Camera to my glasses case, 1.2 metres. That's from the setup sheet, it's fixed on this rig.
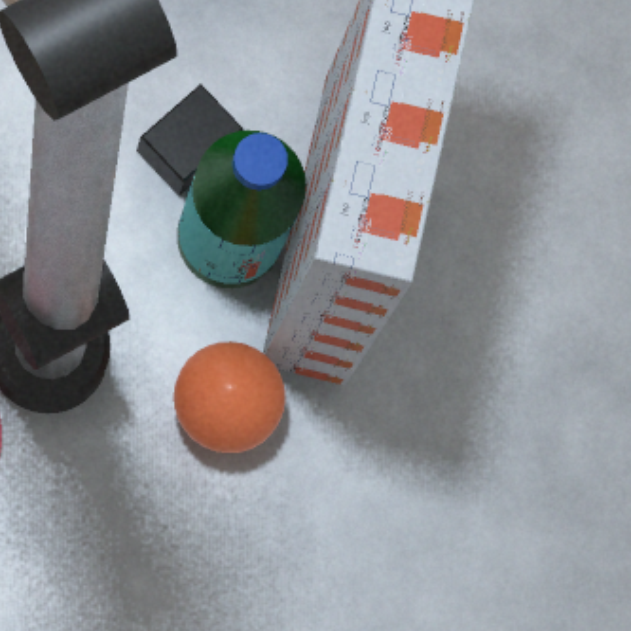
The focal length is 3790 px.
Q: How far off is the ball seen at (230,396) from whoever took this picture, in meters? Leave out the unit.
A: 2.23
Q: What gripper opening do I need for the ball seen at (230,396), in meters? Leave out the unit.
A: 0.07
